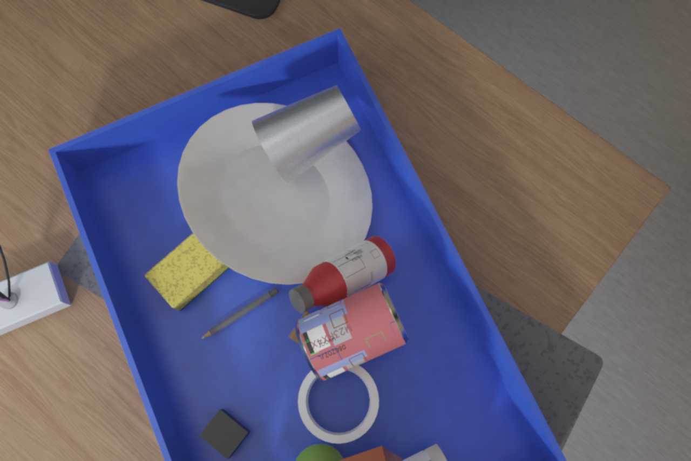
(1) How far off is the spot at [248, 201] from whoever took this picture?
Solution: Close to 31.5 inches.
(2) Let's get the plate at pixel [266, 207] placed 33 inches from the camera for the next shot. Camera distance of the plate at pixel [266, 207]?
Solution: I'd say 31.7 inches.
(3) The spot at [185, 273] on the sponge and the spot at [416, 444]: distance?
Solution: Roughly 13.8 inches.
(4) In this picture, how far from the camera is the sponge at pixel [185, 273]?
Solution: Close to 31 inches.
